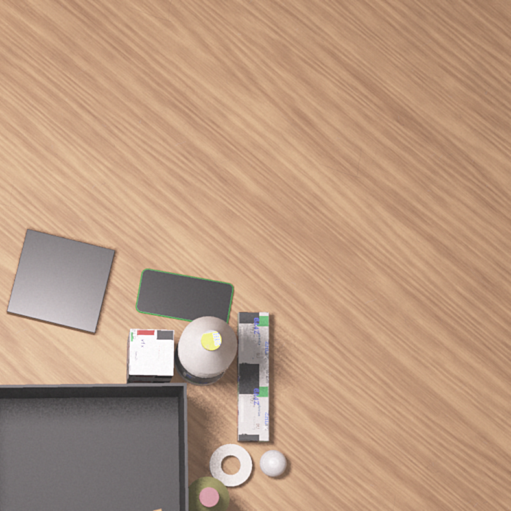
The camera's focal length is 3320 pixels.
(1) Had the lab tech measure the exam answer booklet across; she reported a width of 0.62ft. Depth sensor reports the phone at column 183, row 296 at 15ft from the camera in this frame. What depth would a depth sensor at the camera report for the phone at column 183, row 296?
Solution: 15ft
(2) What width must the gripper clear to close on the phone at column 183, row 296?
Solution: approximately 0.2ft
